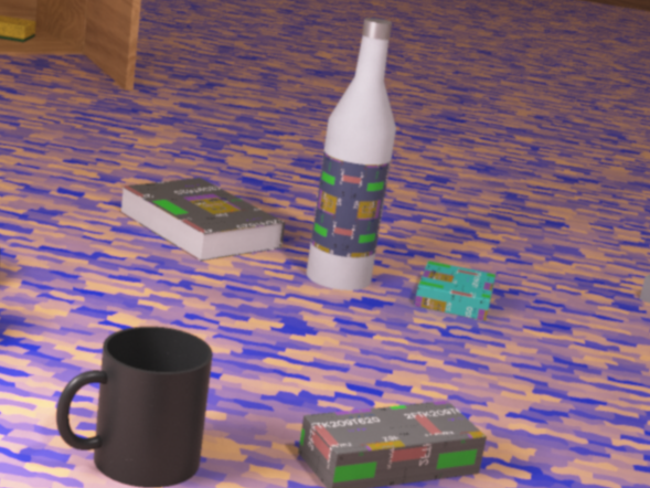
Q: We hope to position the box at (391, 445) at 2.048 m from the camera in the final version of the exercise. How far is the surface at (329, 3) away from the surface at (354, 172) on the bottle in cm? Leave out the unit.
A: 212.9
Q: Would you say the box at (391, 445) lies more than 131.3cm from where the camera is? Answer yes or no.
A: no
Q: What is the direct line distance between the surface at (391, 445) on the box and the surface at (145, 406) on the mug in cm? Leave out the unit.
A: 20.4
